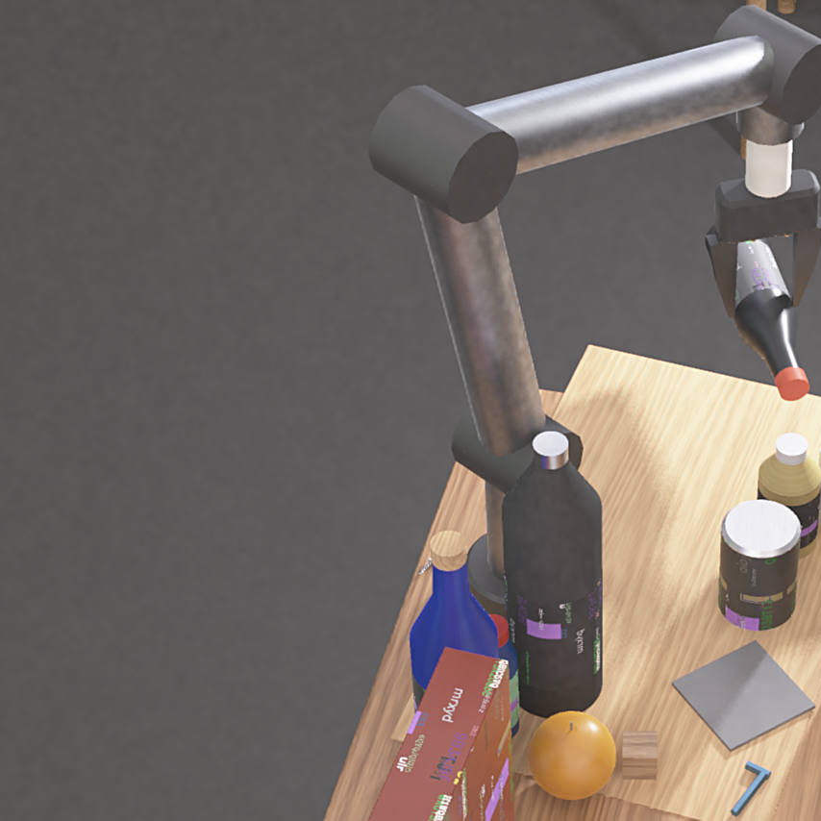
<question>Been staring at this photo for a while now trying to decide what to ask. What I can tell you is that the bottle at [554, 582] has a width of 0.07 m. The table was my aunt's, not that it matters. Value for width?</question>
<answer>0.07 m, going by the figure you gave.</answer>
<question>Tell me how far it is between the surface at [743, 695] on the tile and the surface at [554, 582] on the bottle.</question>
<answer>Straight line: 0.2 m.</answer>
